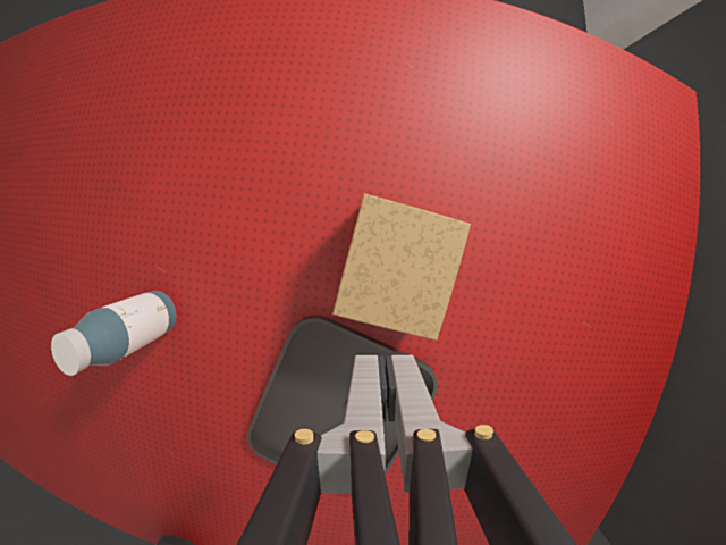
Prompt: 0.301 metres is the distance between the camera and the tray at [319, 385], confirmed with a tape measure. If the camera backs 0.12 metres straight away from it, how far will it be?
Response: 0.421 metres

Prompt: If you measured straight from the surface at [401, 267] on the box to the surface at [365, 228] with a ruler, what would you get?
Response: 0.033 metres

